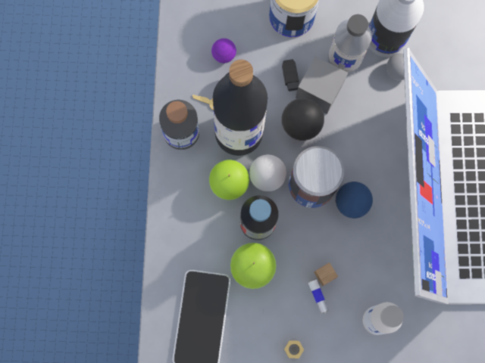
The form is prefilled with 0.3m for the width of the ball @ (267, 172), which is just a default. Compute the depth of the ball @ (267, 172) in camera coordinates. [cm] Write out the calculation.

Actual size ≈ 5.5 cm
Edges: (249, 173), (286, 173)
Apparent size = 286 − 249 = 37 px
Focal length ≈ 870 px
Distance = focal length × actual size ÷ apparent size = 870 × 5.5 ÷ 37 = 129.3 cm
